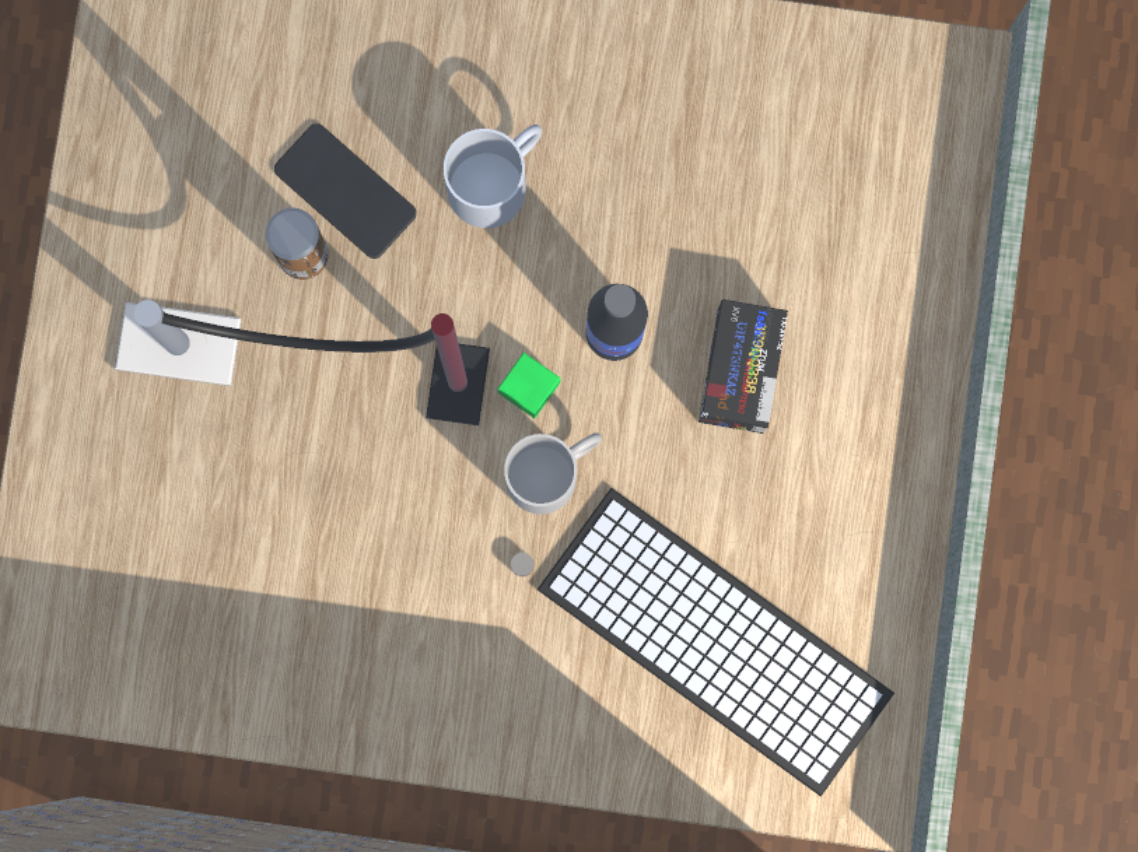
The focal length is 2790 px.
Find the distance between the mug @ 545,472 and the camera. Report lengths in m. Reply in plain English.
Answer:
The camera depth at the mug @ 545,472 is 2.9 meters.
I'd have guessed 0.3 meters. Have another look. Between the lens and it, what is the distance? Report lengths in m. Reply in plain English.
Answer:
The mug @ 545,472 has a depth from the camera of 2.9 meters.
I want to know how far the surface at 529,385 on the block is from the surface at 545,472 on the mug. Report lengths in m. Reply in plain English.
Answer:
The vector from the surface at 529,385 on the block to the surface at 545,472 on the mug has a length of 0.1 meters.
